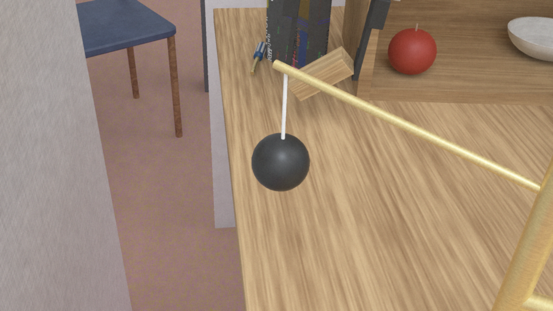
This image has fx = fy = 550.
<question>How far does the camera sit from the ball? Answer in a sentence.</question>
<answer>It's 35.4 centimeters away.</answer>
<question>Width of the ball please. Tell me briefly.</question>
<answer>Roughly 3.8 centimeters.</answer>
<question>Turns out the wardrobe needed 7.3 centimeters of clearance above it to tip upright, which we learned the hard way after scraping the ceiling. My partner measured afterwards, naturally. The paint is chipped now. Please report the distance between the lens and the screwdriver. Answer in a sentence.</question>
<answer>It's about 82.4 centimeters away.</answer>
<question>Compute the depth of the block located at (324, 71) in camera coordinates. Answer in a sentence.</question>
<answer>The block located at (324, 71) sits about 61.1 centimeters away.</answer>
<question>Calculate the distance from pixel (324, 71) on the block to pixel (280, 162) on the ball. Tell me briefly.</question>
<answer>About 27.9 centimeters, straight-line.</answer>
